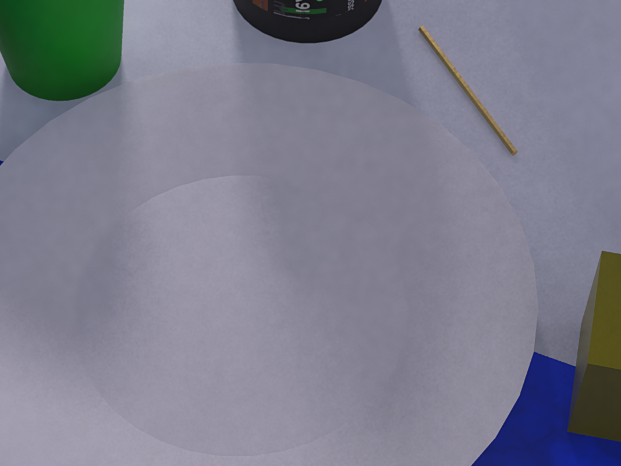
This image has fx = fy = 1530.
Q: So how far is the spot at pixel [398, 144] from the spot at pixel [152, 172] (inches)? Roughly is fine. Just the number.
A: 4
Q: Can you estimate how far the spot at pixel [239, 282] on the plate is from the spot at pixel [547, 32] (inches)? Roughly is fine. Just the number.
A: 7
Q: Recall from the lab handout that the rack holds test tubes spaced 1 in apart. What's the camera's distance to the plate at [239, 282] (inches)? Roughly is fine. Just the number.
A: 23
